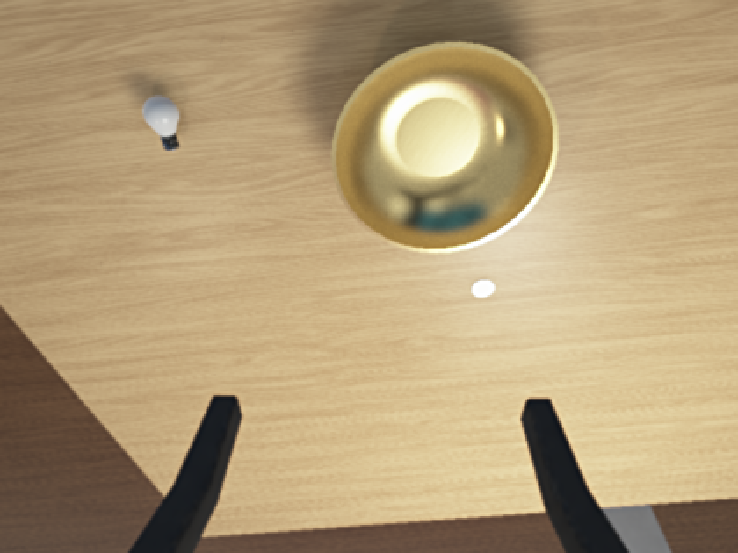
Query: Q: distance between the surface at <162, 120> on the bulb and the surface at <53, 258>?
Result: About 20 cm
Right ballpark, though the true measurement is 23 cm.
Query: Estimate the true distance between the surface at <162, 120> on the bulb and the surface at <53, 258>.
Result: 23 cm
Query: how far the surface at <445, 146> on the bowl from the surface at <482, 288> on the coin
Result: About 18 cm
